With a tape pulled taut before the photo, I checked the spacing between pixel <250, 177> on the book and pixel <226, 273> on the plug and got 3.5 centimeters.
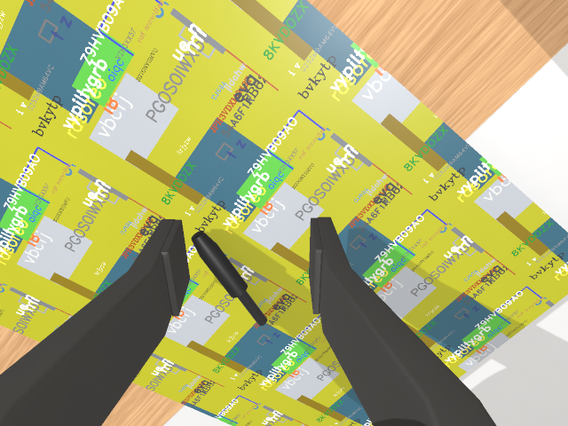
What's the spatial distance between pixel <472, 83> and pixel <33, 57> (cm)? 13.5 centimeters
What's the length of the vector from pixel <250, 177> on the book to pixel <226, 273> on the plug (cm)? 3.5 centimeters
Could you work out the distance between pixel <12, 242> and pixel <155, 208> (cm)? 5.2 centimeters
